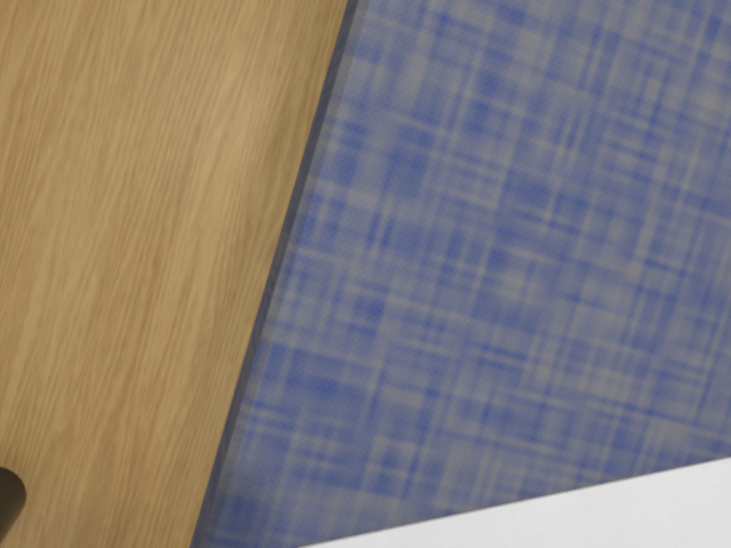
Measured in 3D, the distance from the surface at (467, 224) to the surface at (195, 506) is 102.7 centimetres.
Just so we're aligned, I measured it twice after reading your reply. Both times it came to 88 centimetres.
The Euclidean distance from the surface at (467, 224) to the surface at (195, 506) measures 88 centimetres.
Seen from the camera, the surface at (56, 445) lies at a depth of 88.4 centimetres.
